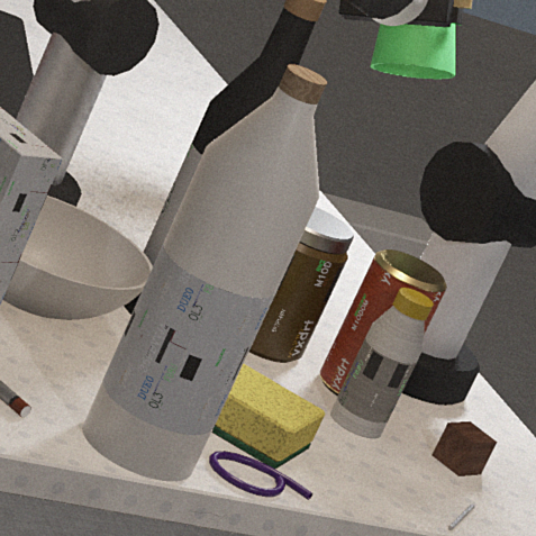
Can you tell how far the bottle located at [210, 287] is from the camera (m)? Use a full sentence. The distance between the lens and the bottle located at [210, 287] is 1.89m.
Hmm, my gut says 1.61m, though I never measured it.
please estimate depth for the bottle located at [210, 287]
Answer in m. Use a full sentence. The z-distance from the camera to the bottle located at [210, 287] is 1.89m.
